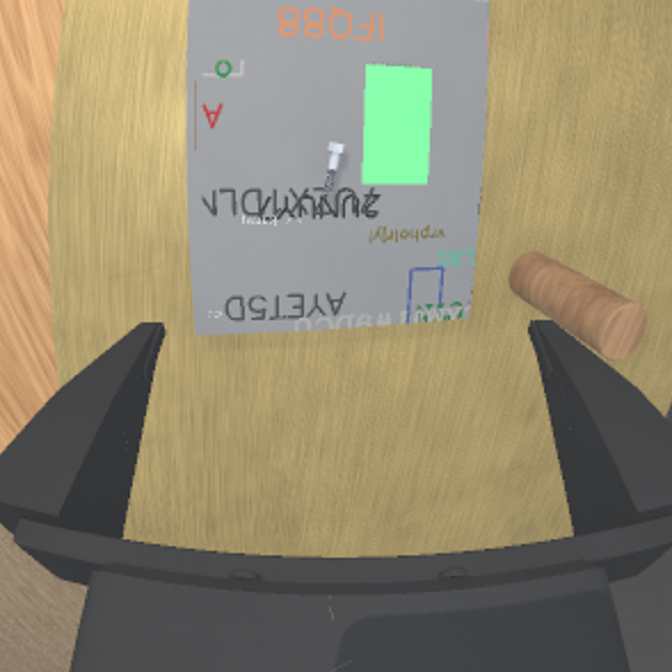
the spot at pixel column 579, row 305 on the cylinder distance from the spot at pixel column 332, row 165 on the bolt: 11.8 cm
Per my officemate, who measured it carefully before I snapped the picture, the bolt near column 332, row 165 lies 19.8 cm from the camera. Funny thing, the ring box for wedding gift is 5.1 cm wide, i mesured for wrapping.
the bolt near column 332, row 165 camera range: 19.8 cm
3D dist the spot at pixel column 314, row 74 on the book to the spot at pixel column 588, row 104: 14.5 cm
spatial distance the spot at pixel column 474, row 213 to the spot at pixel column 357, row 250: 5.7 cm
